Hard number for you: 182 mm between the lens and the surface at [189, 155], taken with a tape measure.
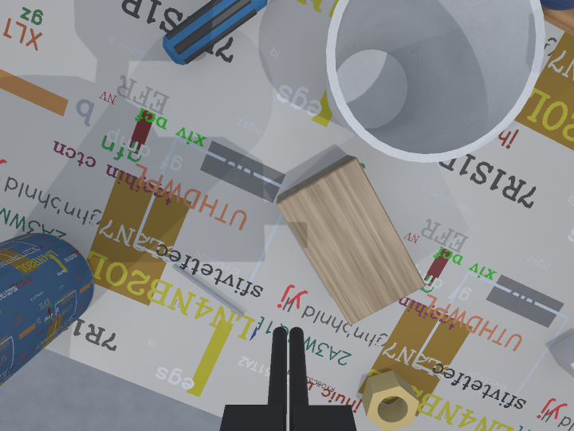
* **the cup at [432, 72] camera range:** 148 mm
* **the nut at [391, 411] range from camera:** 207 mm
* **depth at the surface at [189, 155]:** 182 mm
